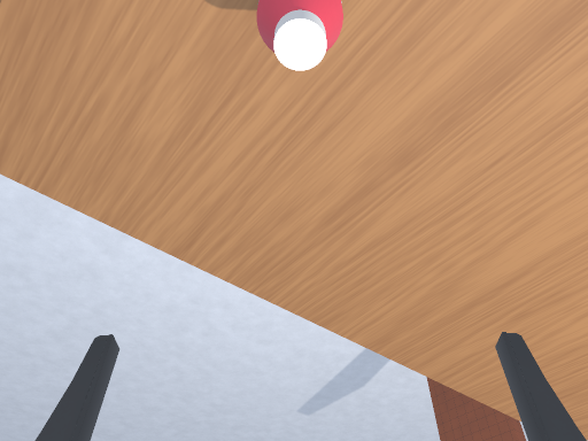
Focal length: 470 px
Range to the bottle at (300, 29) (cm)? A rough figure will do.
26 cm

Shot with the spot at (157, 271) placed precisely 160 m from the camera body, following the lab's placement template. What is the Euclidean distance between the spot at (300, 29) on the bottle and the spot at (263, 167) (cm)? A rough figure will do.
23 cm

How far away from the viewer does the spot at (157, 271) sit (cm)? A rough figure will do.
It looks closer to 164 cm, so I'd double-check that 160 m.

